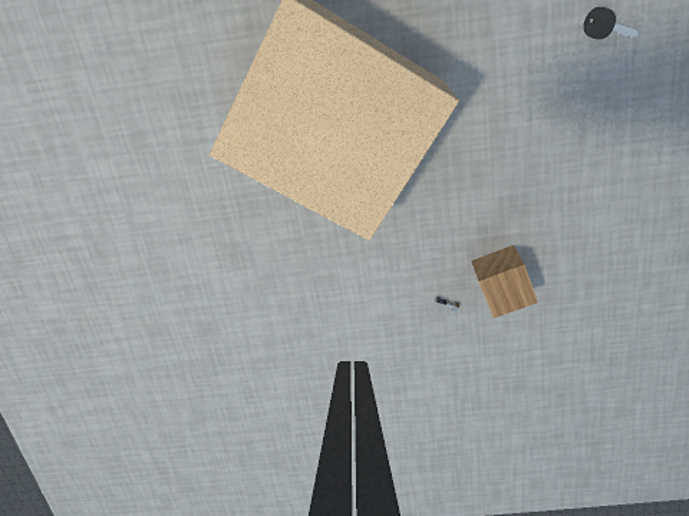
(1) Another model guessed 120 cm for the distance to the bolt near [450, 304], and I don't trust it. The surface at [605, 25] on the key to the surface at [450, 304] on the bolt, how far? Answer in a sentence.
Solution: As the crow flies, the surface at [605, 25] on the key to the surface at [450, 304] on the bolt is 28.2 cm.
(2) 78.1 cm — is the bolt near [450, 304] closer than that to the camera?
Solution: Yes
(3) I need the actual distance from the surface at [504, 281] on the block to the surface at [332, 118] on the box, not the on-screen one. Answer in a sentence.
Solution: The vector from the surface at [504, 281] on the block to the surface at [332, 118] on the box has a length of 22.3 cm.
